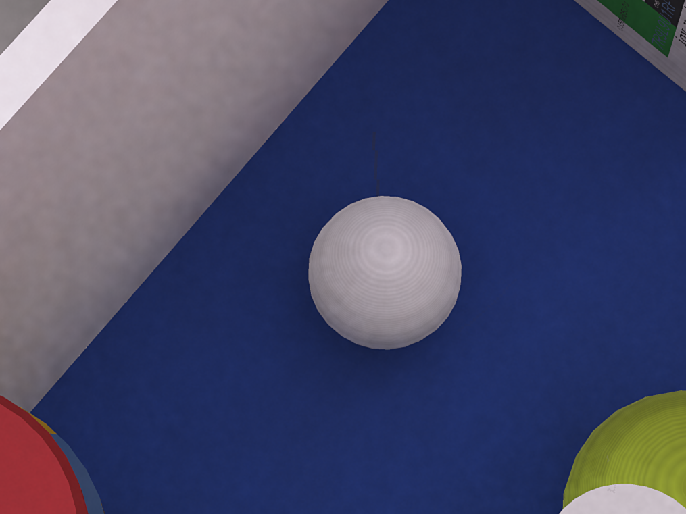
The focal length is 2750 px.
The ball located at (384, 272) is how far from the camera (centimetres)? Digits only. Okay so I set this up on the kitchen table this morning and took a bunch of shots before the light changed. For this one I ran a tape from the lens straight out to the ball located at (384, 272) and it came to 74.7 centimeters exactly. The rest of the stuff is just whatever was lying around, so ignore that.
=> 74.7
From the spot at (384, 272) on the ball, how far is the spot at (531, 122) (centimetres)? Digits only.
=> 8.5
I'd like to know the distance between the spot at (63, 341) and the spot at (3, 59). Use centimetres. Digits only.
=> 16
